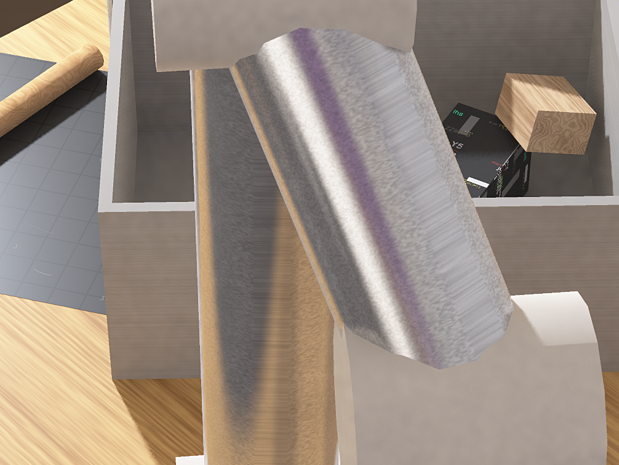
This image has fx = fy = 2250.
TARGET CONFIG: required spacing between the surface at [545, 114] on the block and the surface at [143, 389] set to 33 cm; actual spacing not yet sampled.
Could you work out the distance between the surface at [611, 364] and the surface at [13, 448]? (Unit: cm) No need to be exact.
45 cm
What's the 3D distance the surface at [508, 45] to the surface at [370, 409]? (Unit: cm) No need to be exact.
92 cm
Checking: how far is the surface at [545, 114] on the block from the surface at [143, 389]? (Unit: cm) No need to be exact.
38 cm
